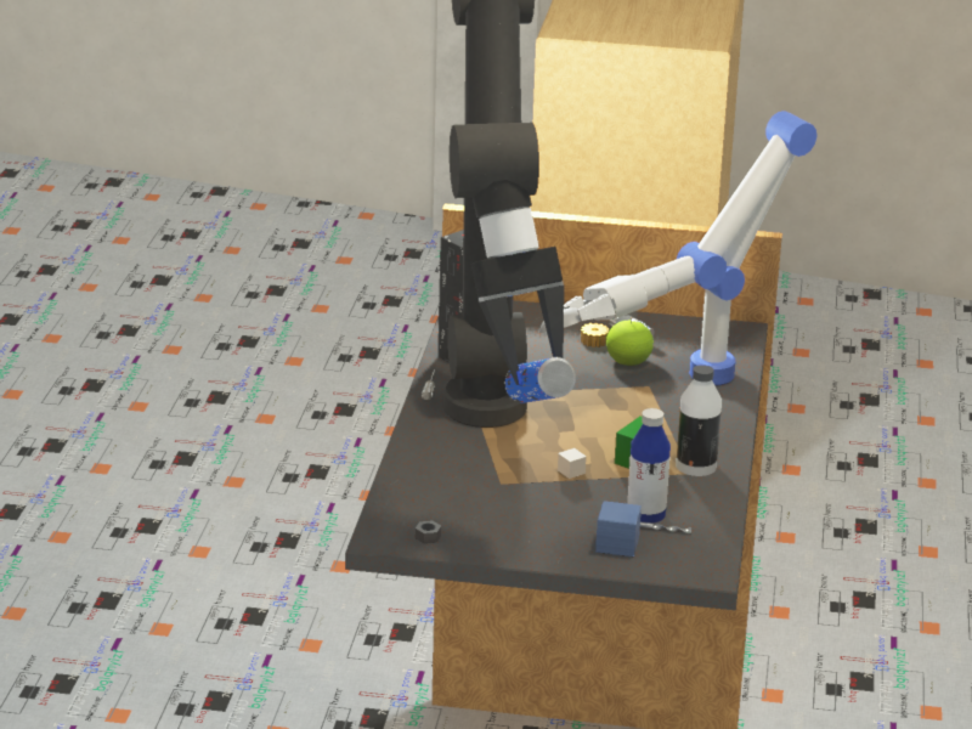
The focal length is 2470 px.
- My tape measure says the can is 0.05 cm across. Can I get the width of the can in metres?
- I think there's been a mix-up: it looks like 0.05 metres, not 0.05 cm.
